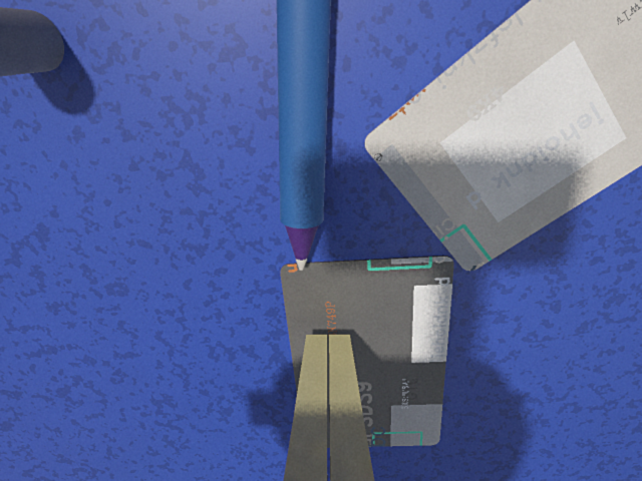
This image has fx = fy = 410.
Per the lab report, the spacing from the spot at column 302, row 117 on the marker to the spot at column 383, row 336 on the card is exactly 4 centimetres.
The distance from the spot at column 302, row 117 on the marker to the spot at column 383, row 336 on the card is 4 centimetres.
